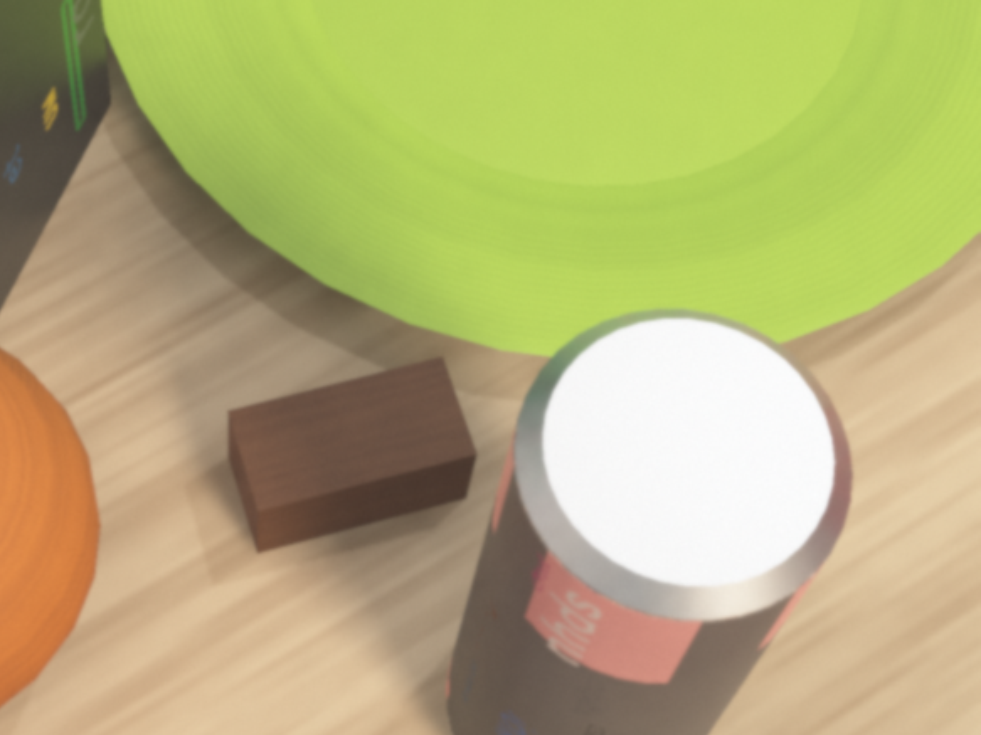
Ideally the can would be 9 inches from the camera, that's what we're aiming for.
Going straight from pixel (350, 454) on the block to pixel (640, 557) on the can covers 5 inches.
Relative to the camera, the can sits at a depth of 13 inches.
